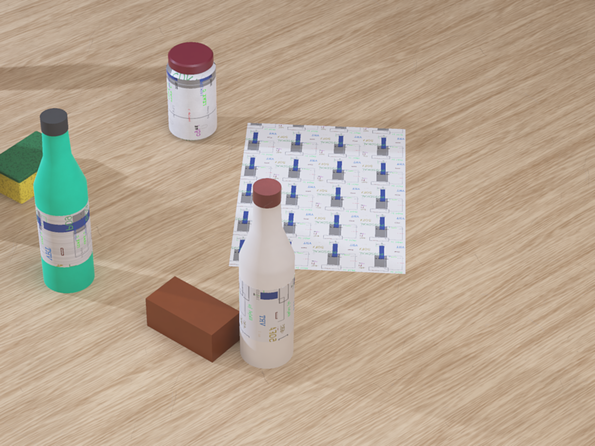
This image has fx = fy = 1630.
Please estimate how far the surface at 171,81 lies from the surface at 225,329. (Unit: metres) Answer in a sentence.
The straight-line distance between the surface at 171,81 and the surface at 225,329 is 0.42 metres.
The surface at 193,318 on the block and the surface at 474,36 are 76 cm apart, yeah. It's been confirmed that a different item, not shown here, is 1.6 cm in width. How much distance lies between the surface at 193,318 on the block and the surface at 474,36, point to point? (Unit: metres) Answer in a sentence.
Measured point to point, the surface at 193,318 on the block and the surface at 474,36 are 0.76 metres apart.
